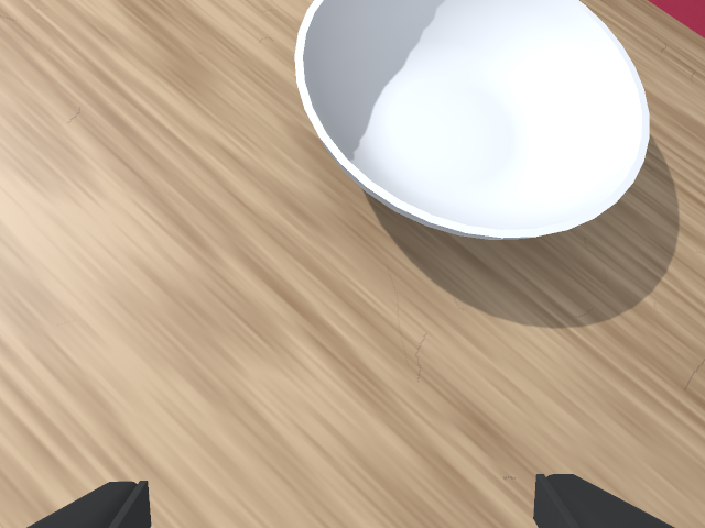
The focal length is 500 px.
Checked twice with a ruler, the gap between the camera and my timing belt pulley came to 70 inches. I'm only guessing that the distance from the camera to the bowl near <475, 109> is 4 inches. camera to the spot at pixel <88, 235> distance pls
7.2 inches

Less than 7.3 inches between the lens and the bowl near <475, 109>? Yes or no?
No

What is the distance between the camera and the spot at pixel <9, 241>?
7 inches

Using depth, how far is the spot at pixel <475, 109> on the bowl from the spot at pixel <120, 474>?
7.8 inches

